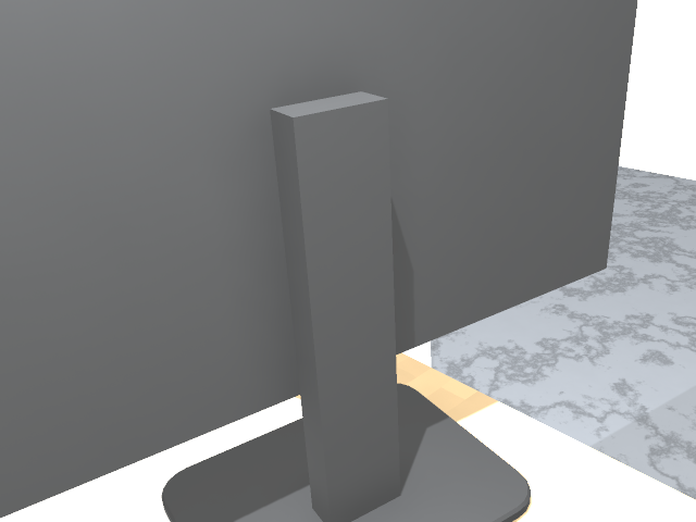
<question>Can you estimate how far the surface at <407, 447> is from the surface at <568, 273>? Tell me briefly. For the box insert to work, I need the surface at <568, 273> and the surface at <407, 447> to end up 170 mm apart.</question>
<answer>Close to 181 mm.</answer>
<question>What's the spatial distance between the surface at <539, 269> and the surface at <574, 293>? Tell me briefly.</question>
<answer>Around 2079 mm.</answer>
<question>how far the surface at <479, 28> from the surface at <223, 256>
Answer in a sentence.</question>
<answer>The distance is about 199 mm.</answer>
